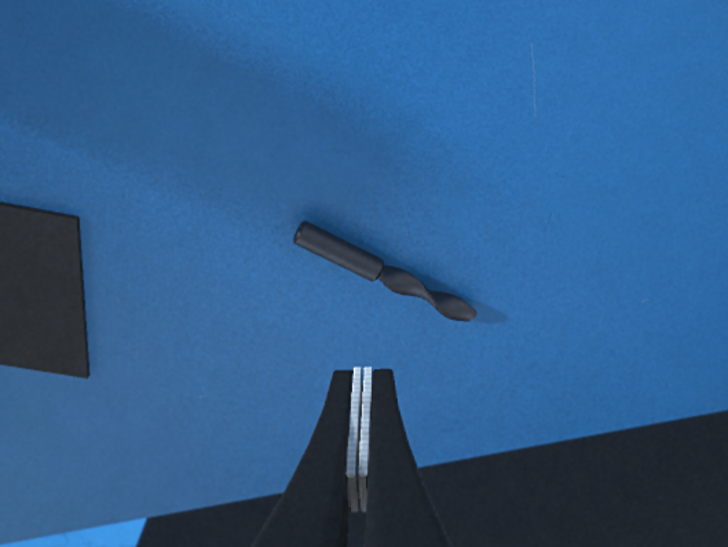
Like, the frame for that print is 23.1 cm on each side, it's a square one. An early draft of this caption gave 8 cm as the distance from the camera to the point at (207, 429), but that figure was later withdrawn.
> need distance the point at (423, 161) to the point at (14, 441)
25.5 cm
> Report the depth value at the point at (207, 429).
33.1 cm
